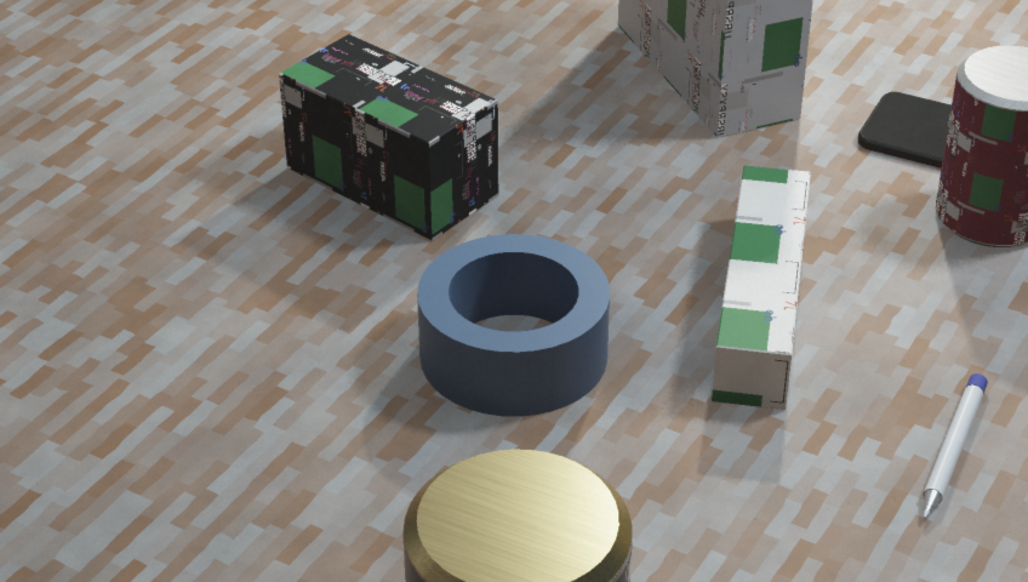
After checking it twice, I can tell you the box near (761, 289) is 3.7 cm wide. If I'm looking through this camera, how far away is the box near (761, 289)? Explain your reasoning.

True size ≈ 3.7 cm (from the question)
Edge pixels: (726, 283), (798, 290)
Apparent size = √((798 - 726)² + (290 - 283)²) = 72 px
Focal length ≈ 1920 px
Distance = focal length · true size / apparent size = 1920 · 3.7 / 72 = 98.7 cm
